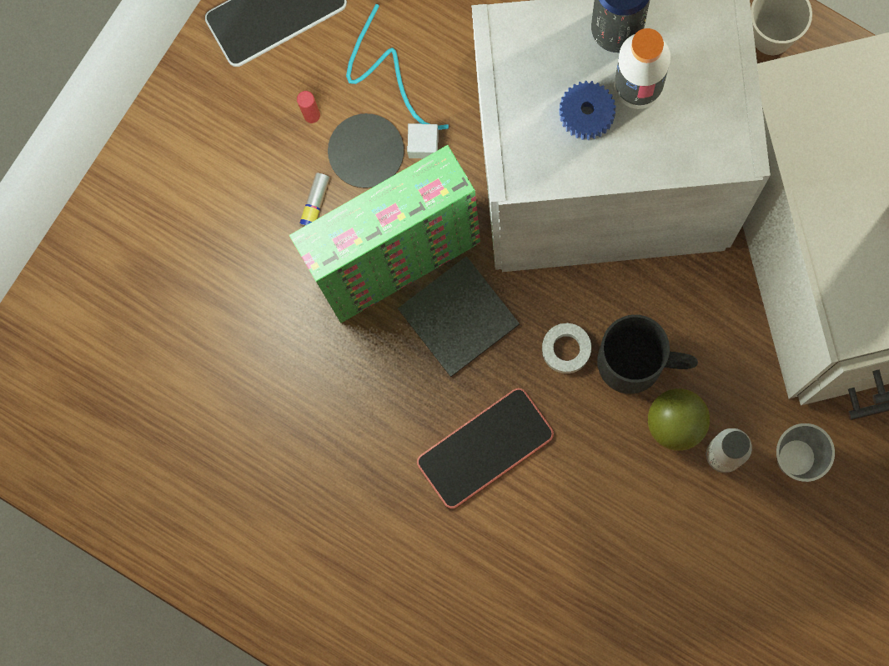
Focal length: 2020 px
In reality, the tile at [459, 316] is 10cm wide.
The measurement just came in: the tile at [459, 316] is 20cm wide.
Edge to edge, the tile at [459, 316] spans 20cm.
